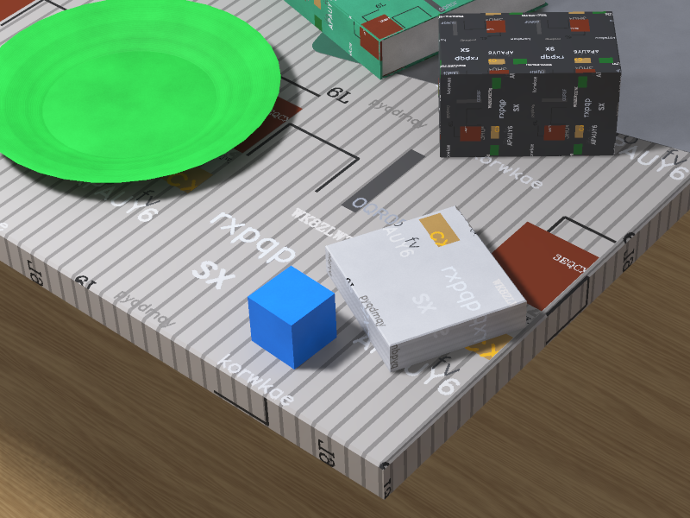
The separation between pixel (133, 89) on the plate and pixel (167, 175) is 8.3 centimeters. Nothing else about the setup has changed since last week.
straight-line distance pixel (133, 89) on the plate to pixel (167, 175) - 8.3 centimeters
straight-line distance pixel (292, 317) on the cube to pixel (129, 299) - 10.7 centimeters
